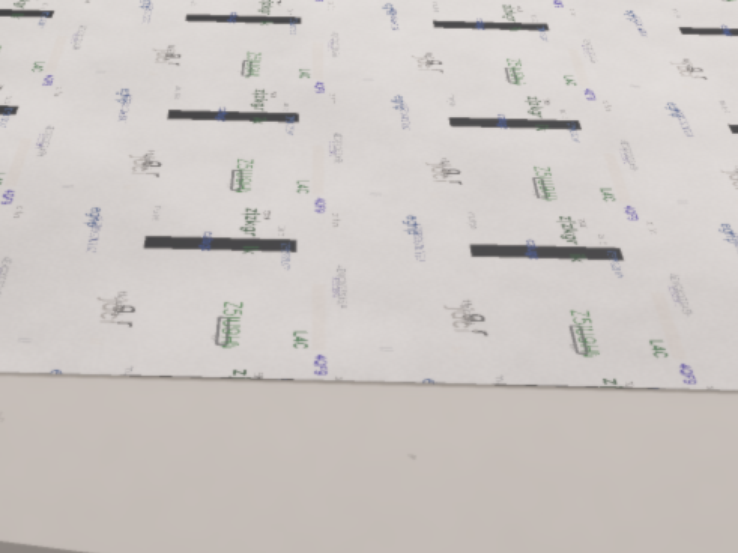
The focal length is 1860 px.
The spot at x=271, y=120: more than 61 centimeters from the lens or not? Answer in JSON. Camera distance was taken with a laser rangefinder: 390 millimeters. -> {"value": false}
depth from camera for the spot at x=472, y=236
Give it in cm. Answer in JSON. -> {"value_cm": 34.6}
